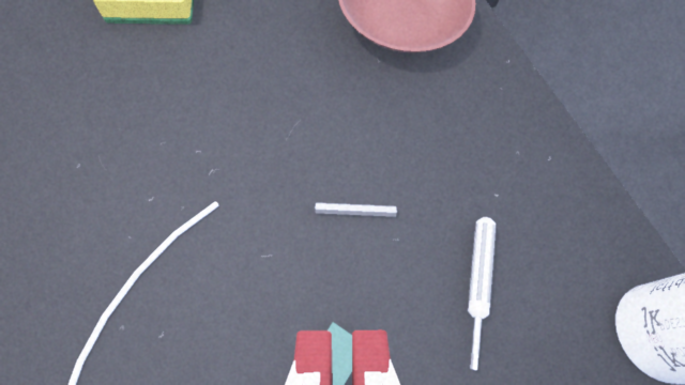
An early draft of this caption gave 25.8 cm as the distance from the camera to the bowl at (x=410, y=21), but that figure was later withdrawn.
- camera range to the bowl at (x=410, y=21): 40.6 cm
